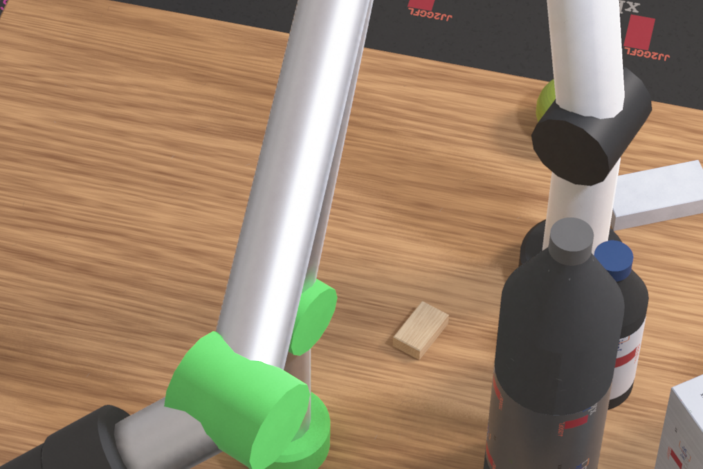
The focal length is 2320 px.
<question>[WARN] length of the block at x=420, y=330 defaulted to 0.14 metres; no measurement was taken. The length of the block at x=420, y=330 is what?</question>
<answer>Maybe 0.05 metres.</answer>
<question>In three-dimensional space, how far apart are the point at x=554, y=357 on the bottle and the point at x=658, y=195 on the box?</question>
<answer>It comes to 0.4 metres.</answer>
